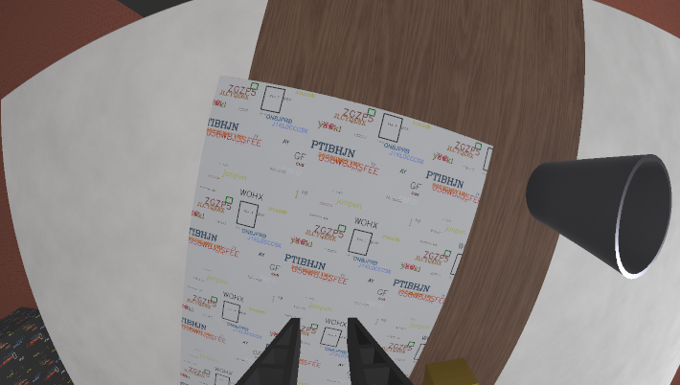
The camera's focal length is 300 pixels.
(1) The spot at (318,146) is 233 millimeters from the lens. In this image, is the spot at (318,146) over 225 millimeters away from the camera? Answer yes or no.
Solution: Yes
